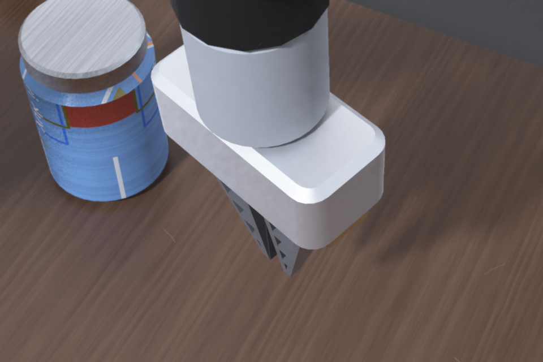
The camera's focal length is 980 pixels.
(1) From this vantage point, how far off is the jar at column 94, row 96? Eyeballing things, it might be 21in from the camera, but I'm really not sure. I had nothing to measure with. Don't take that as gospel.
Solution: 20.1in
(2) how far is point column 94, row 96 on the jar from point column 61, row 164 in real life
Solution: 2.6in
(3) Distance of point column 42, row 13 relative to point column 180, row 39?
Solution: 6.1in
